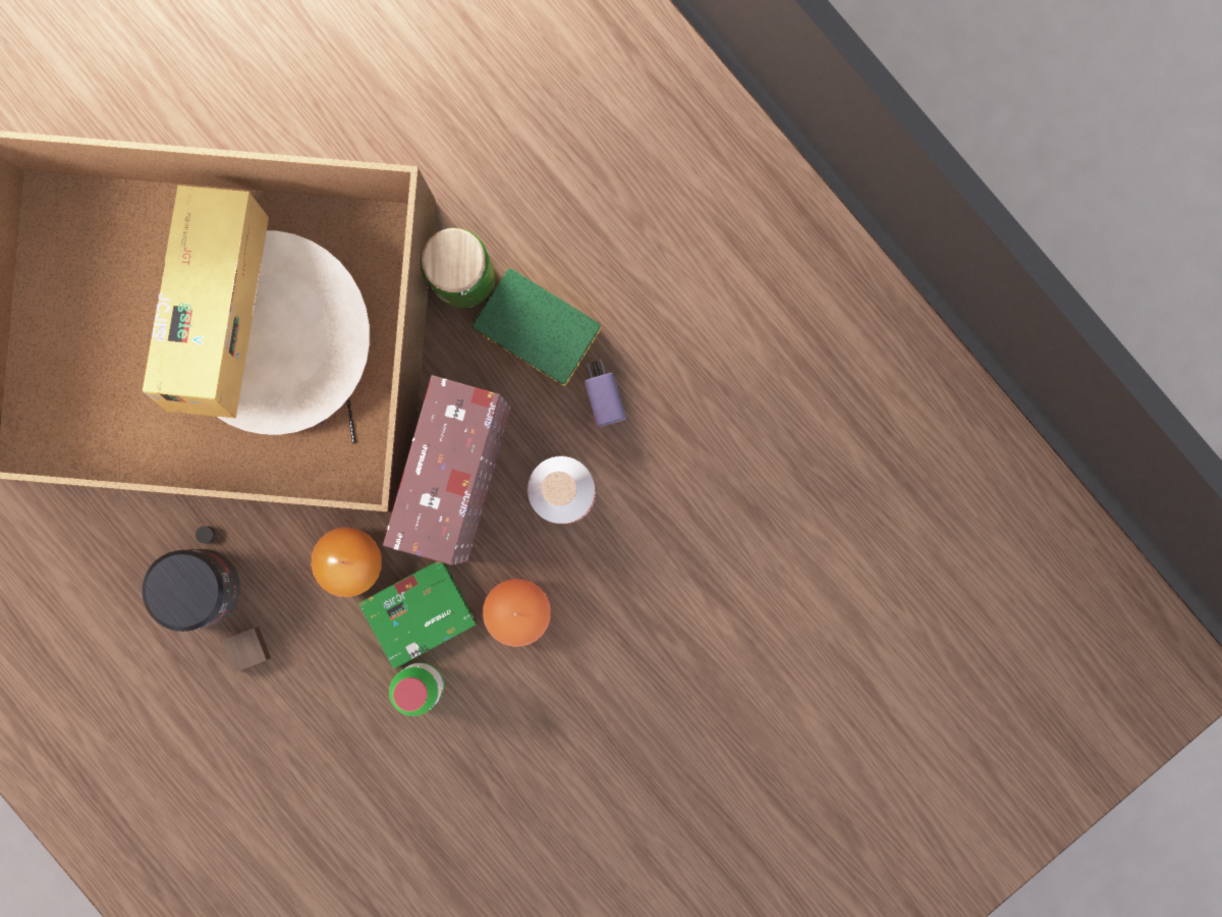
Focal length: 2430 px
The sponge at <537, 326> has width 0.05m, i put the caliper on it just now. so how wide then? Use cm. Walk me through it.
Real span ≈ 5.0 cm (from the question)
No estimate is needed, so the answer is 5.0 cm.
